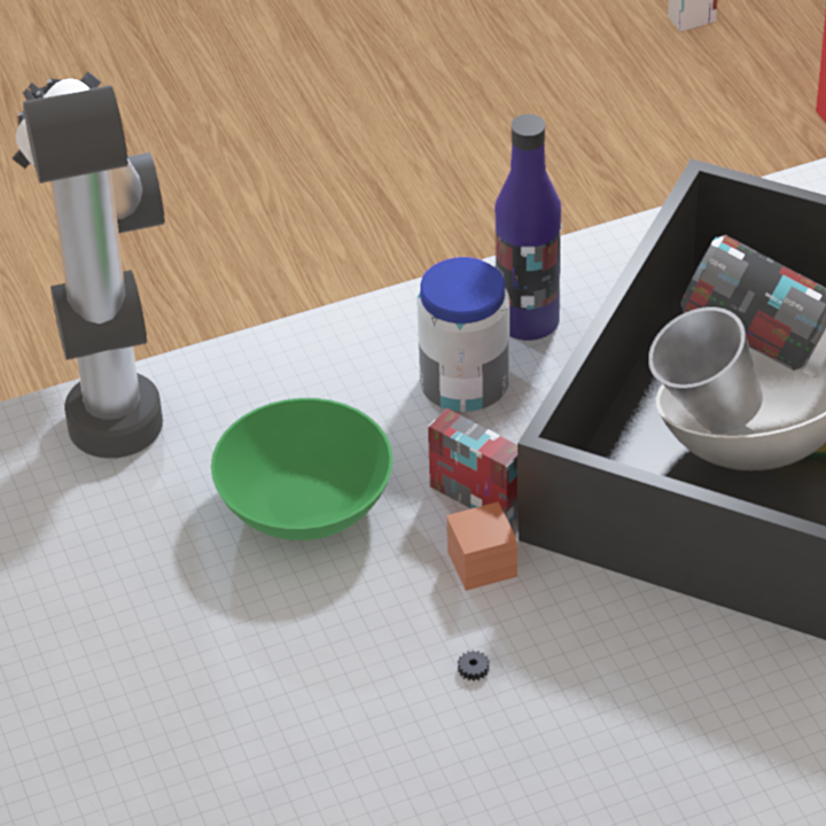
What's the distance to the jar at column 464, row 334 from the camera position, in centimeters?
233 centimeters
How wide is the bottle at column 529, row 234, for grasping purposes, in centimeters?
6 centimeters
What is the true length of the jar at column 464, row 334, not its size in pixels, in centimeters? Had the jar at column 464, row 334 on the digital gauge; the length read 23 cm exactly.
23 centimeters
